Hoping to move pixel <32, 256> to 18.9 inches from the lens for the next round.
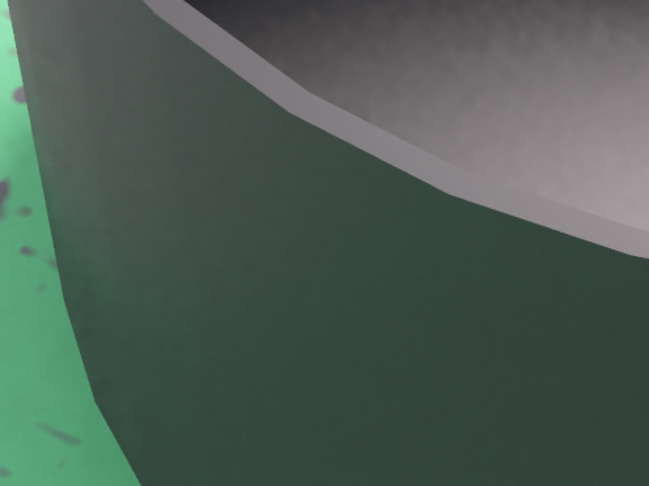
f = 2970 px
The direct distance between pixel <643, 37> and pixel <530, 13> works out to 0.7 inches.
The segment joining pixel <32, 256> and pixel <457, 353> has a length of 5.1 inches.
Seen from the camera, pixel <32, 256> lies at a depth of 16 inches.
